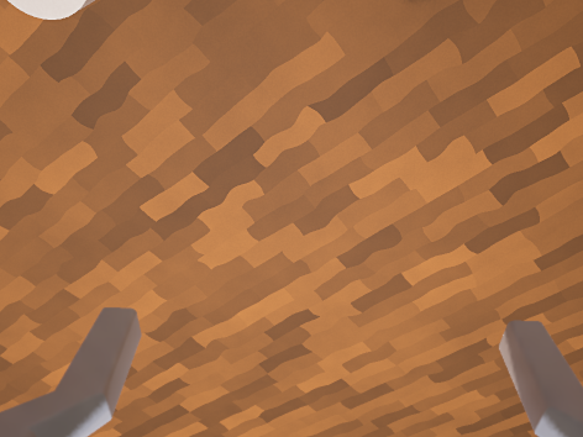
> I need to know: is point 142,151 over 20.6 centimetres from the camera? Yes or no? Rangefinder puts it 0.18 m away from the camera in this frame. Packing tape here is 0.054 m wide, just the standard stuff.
No
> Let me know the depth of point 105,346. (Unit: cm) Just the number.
7.7
